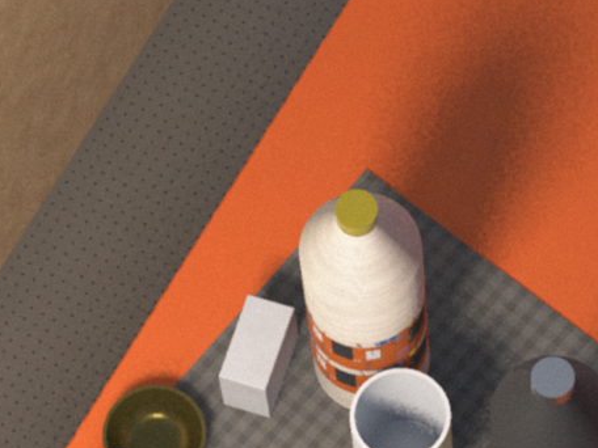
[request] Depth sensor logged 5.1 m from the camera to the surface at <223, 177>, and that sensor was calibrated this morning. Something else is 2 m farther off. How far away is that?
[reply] 7.1 m
